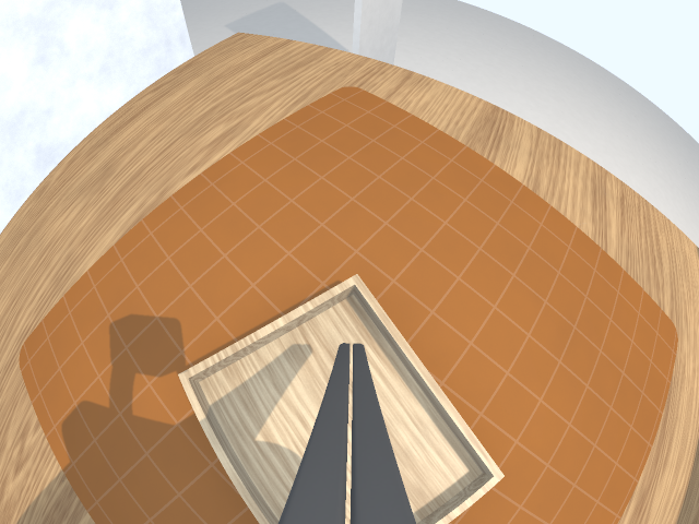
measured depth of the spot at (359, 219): 19 centimetres
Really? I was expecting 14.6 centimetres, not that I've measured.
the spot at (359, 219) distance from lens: 19 centimetres
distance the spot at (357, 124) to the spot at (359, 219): 9.4 centimetres
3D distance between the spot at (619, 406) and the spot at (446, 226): 17 centimetres
